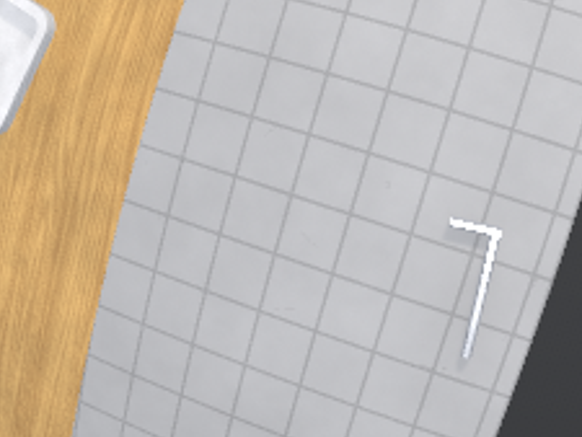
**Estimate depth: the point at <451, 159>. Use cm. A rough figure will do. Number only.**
40

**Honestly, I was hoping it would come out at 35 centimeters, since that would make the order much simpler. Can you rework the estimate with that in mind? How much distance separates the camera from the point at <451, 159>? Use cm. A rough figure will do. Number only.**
40

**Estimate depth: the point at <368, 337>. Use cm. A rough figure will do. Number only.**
42

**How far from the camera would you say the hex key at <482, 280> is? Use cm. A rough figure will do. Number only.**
39

